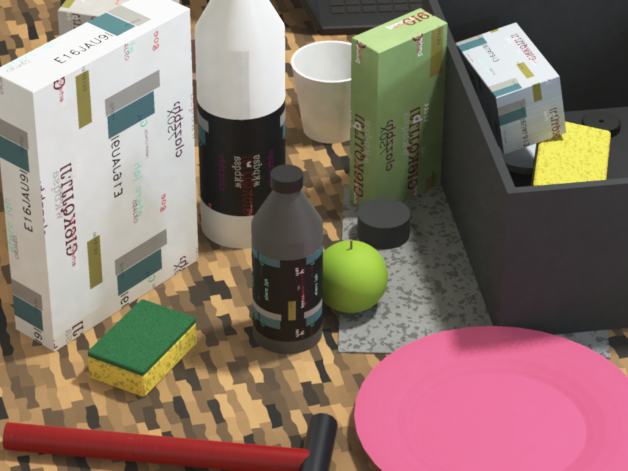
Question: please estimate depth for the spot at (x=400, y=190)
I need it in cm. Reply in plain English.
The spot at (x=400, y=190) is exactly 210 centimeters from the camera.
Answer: The spot at (x=400, y=190) sits 210 centimeters from the camera.

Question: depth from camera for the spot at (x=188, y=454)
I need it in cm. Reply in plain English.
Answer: The range from the camera to the spot at (x=188, y=454) is 178 centimeters.

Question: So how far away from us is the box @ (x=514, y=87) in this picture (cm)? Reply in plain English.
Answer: The z-distance from the camera to the box @ (x=514, y=87) is 206 centimeters.

